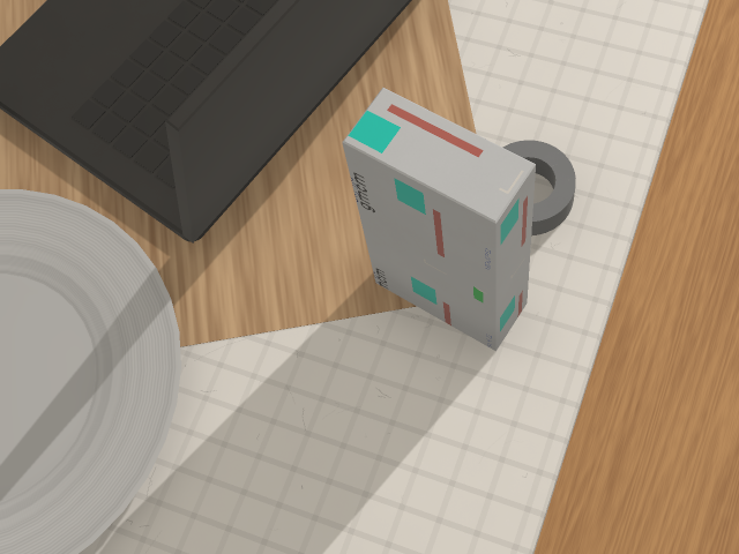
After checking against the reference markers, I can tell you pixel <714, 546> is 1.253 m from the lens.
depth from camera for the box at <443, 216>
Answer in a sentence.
The camera is 0.541 m from the box at <443, 216>.
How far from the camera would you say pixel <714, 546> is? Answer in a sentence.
You said it's 1.253 m.
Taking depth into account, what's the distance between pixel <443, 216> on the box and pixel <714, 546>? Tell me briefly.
Straight line: 0.854 m.
